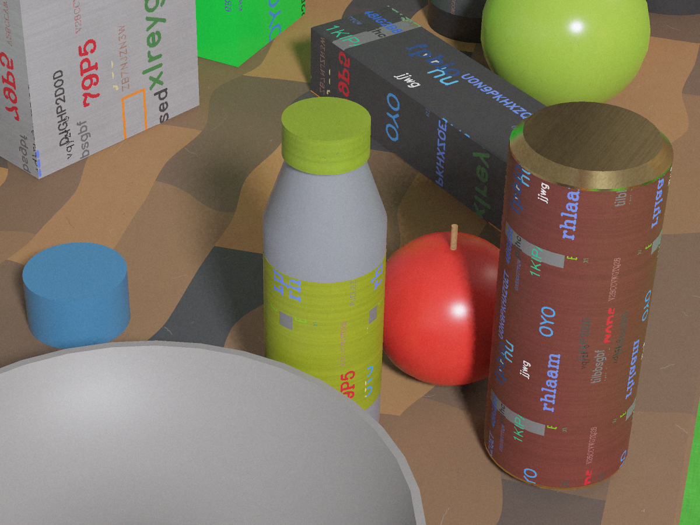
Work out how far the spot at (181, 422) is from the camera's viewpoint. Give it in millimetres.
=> 572
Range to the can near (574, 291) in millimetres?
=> 521
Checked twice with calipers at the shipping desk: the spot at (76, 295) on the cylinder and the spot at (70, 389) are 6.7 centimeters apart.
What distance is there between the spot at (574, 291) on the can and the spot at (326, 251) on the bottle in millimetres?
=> 84
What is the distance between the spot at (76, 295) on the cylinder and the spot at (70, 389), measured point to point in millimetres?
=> 67
